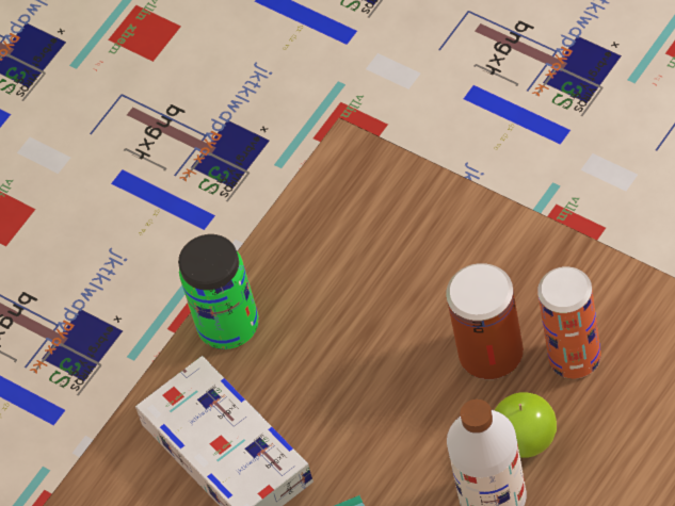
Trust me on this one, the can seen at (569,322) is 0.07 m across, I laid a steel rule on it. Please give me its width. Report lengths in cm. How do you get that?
Physical size ≈ 7.0 cm (given)
So the width is 7.0 cm.
